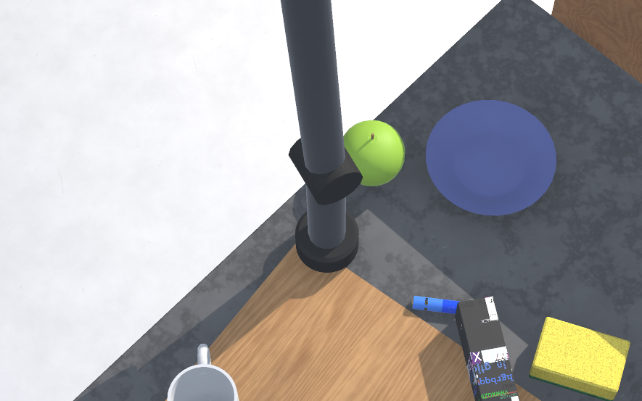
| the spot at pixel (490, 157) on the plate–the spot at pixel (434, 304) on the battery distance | 0.6 feet |
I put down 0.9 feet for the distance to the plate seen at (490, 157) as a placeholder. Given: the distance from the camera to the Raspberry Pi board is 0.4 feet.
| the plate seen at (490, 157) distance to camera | 5.5 feet |
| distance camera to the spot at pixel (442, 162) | 5.5 feet |
